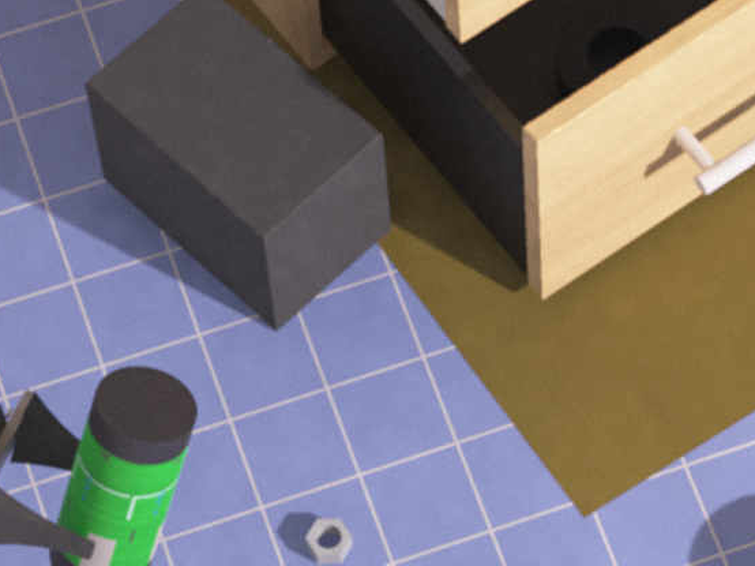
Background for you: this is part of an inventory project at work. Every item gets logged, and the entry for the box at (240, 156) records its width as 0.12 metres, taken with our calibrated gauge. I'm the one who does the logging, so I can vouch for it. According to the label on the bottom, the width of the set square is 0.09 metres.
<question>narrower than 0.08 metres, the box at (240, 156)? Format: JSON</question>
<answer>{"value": false}</answer>
